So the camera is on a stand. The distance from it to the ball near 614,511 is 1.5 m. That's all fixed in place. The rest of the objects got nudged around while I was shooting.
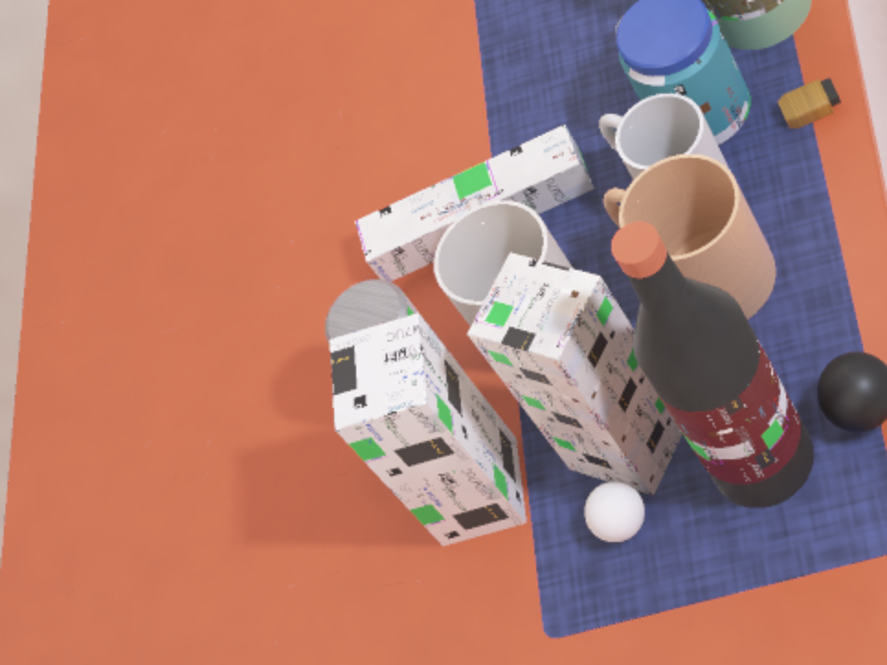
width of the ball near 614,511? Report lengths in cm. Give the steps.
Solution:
Depth = 150.0 cm, as given
Opposite edges: (584, 511), (643, 511)
Size in the image = 643 − 584 = 59 px
Focal length ≈ 2120 px
Physical size = depth × size in the image ÷ focal length = 150.0 × 59 ÷ 2120 = 4.2 cm
